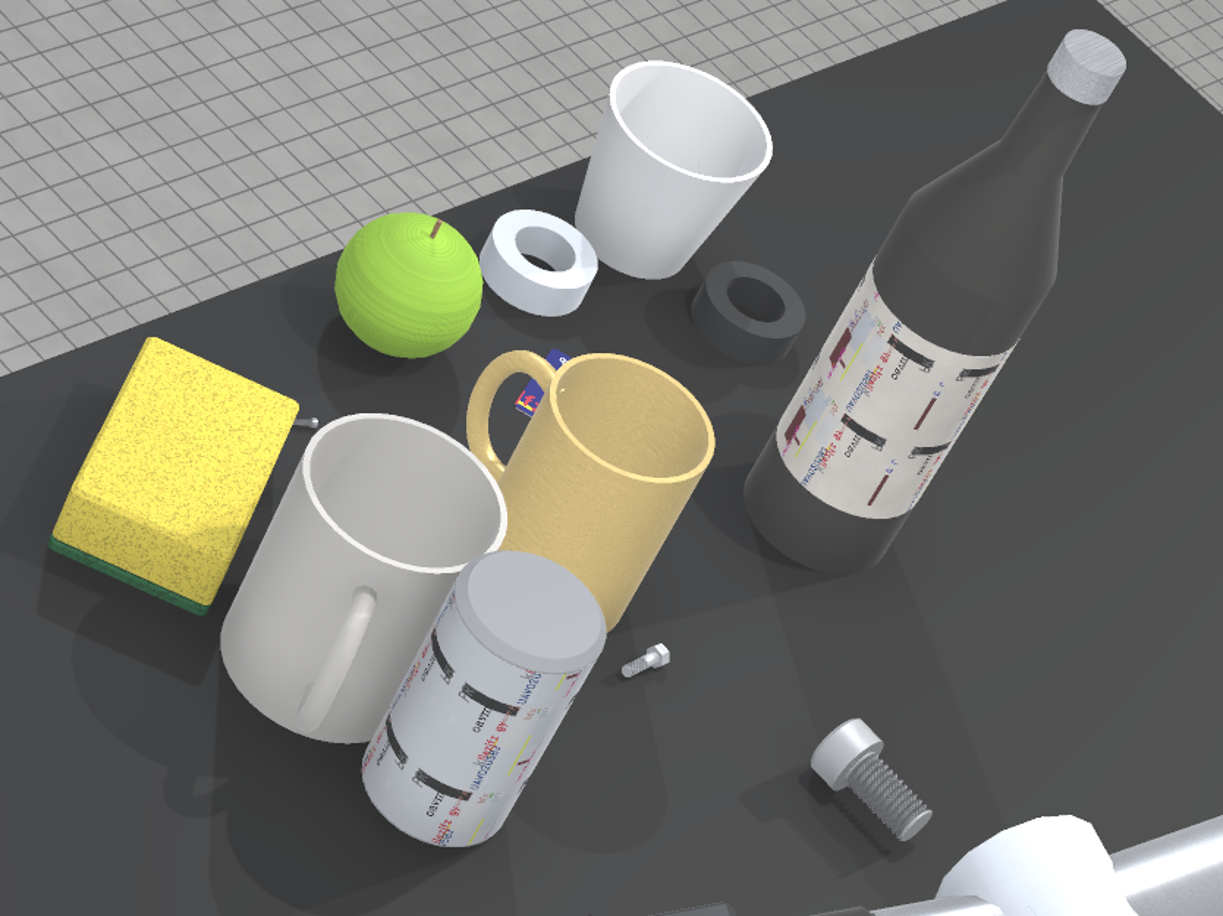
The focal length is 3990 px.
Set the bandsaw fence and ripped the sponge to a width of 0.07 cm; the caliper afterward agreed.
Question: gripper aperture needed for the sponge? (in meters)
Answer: 0.07 cm can't be right. It looks like about 0.07 m.

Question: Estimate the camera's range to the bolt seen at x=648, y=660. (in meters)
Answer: about 1.8 m

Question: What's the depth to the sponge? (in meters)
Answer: about 1.71 m

